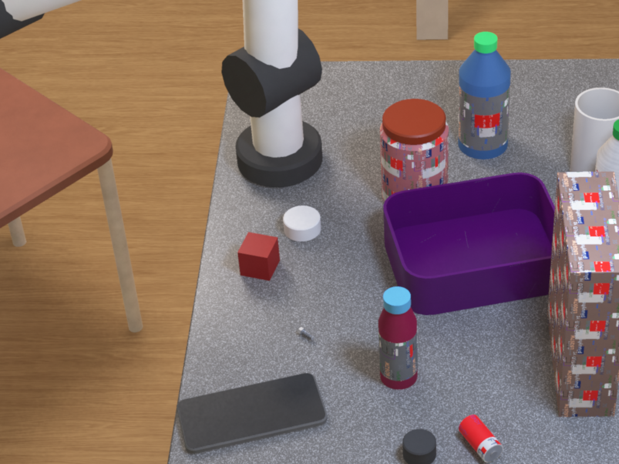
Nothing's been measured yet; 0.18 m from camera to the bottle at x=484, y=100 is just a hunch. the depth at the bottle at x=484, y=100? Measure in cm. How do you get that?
Physical span: about 6.6 cm
Edges: (458, 95), (509, 95)
Apparent span = 509 - 458 = 51 px
Focal length: about 1480 px
Depth = focal length * physical span / apparent span = 1480 * 6.6 / 51 = 191.5 cm
